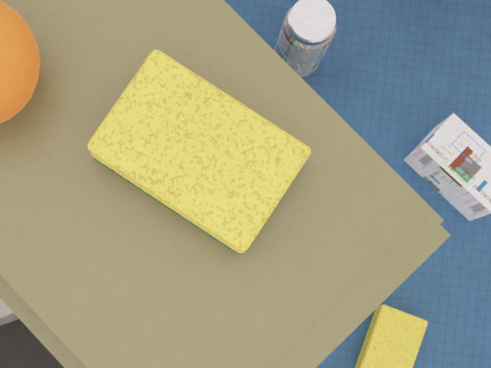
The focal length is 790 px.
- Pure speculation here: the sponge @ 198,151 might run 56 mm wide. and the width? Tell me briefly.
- About 70 mm across.
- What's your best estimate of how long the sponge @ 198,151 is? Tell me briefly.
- 103 mm.
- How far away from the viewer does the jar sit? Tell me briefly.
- Its depth is about 968 mm.
